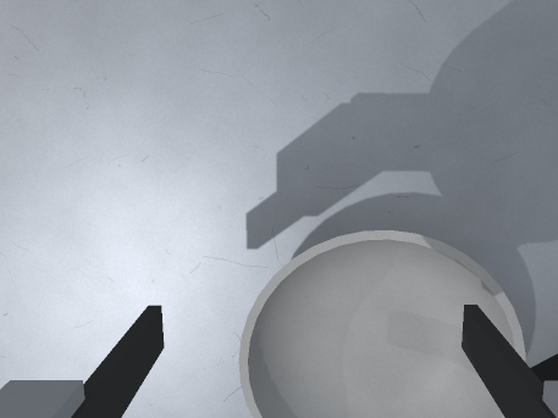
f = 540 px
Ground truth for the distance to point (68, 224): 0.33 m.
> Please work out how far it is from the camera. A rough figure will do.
0.33 m
